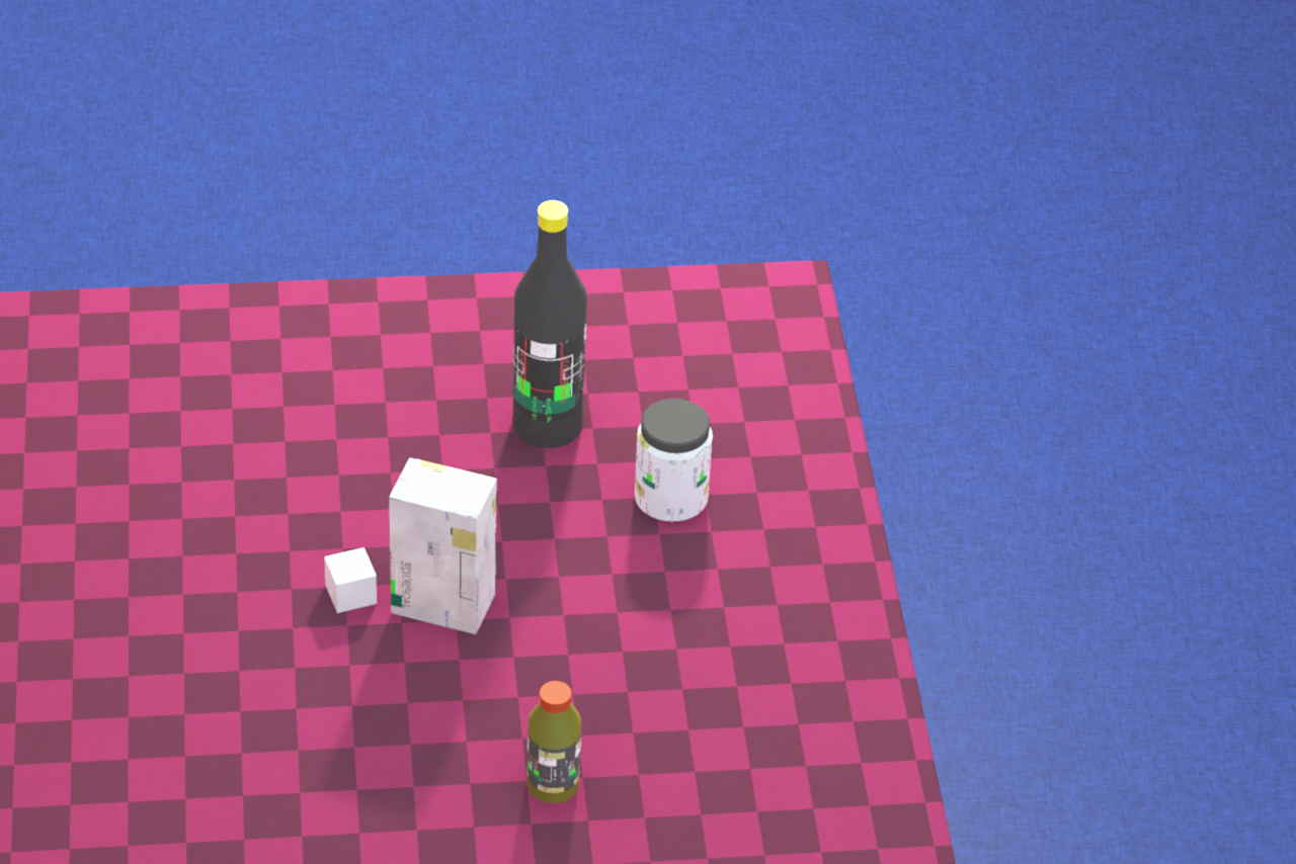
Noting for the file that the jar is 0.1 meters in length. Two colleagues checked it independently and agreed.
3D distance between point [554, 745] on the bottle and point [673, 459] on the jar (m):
0.31
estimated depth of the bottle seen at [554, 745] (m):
2.65
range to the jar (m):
2.86
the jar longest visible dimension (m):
0.1
